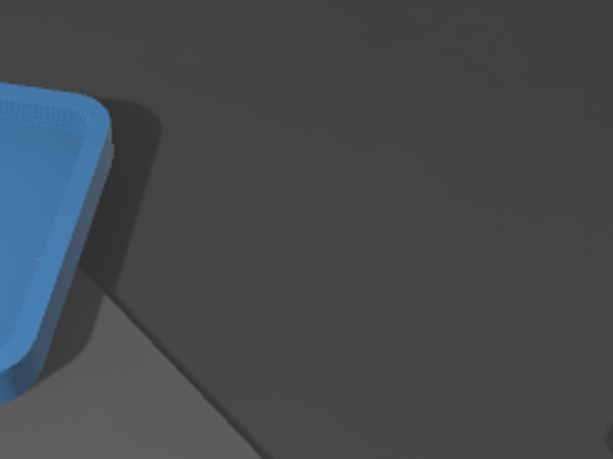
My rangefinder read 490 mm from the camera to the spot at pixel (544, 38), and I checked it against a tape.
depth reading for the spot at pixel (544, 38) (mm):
490
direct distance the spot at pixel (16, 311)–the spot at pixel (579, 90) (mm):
277
